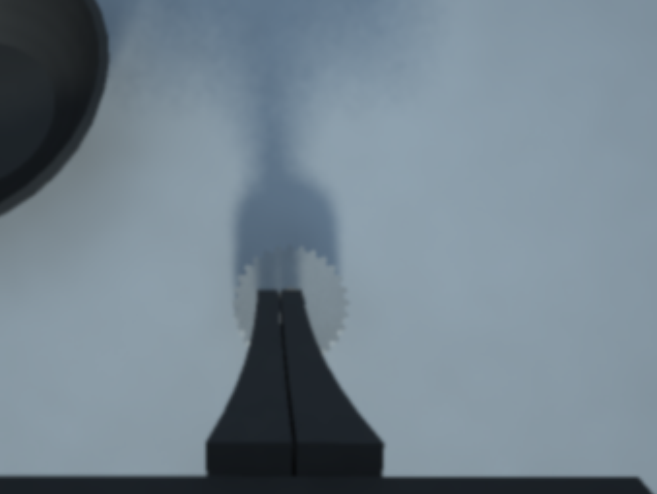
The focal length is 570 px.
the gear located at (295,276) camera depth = 162 mm
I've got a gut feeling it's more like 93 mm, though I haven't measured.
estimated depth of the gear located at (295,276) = 162 mm
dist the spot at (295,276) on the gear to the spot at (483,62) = 109 mm
